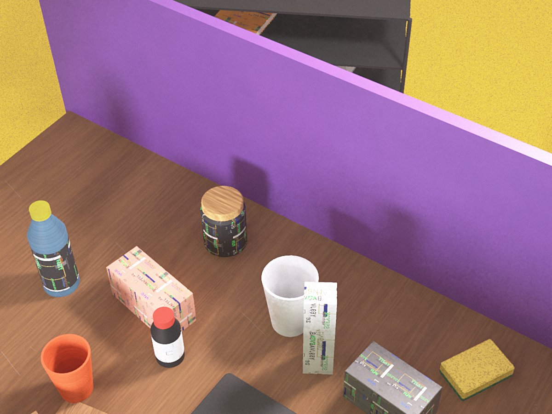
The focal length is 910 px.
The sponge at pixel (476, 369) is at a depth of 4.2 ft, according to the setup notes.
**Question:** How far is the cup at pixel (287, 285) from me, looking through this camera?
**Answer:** 4.4 ft

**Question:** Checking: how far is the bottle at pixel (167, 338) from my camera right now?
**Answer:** 4.2 ft

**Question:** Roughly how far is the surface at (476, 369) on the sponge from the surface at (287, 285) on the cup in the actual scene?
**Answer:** 1 ft

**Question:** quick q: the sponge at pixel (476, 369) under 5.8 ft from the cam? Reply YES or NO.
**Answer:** YES

